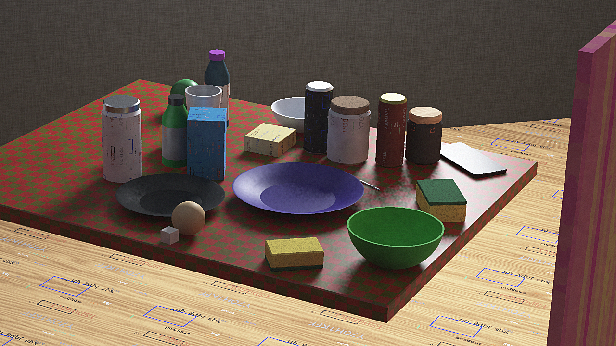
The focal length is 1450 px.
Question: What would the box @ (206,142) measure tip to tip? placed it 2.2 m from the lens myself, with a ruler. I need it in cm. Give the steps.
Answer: Distance = 220.0 cm (given)
Opposite edges: (205, 177), (206, 107)
Apparent span = sqrt((206 - 205)^2 + (177 - 107)^2) = 70 px
Physical span = distance * apparent span / focal length = 220.0 * 70 / 1450 = 10.6 cm
